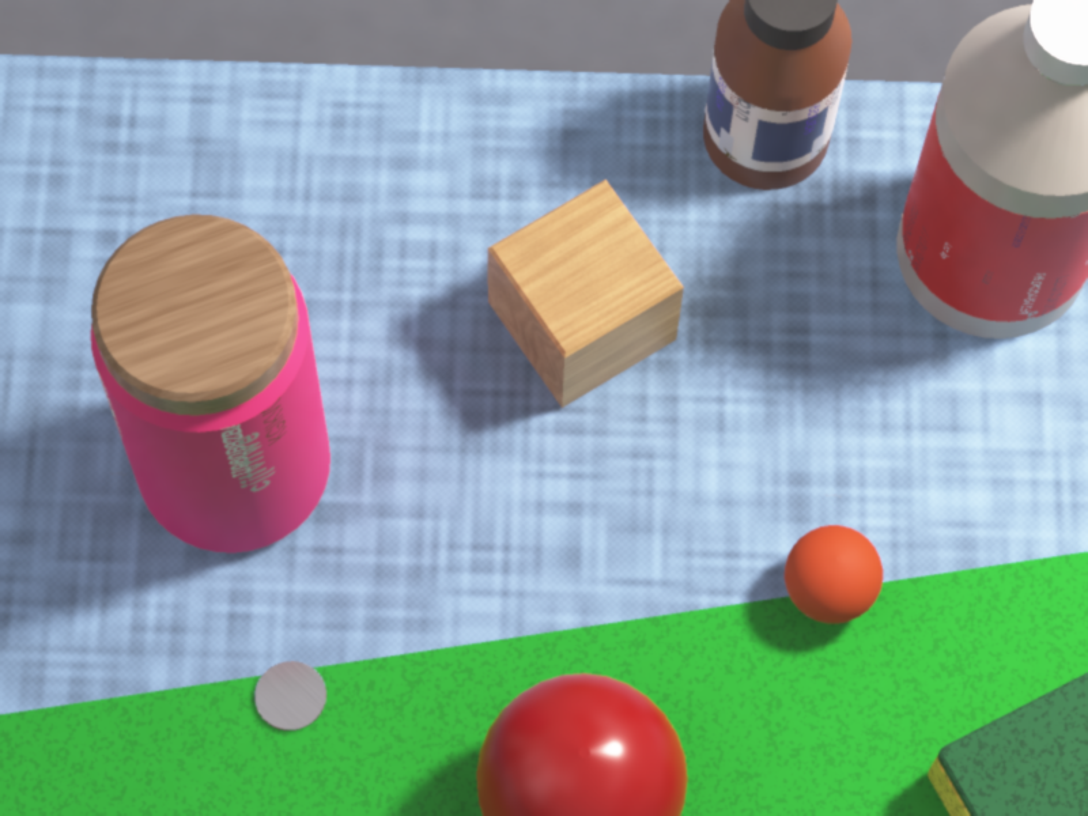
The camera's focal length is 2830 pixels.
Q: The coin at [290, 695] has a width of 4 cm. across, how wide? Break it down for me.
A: Actual size = 4.0 cm (given)
Answer: 4.0 cm
